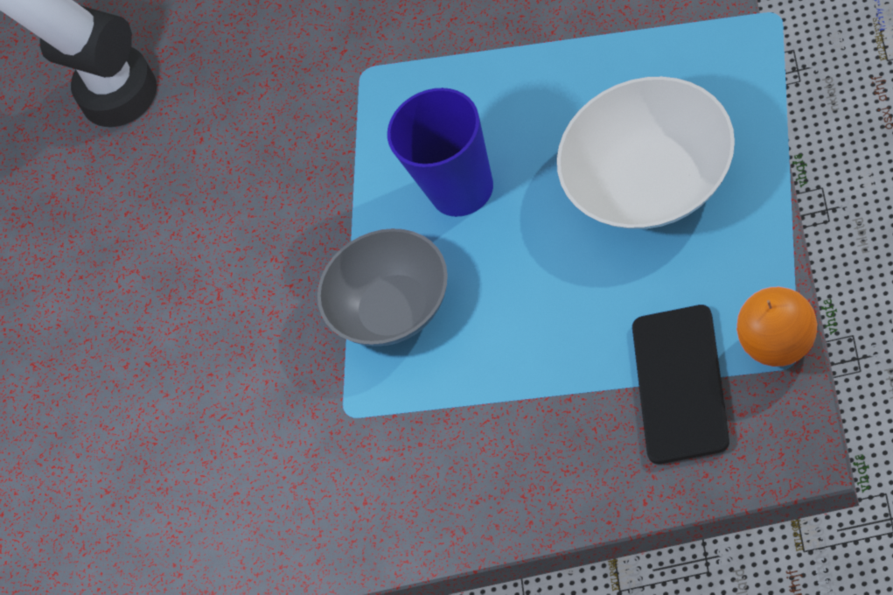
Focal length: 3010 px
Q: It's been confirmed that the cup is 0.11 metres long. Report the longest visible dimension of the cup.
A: 0.11 metres
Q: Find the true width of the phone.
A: 0.07 metres
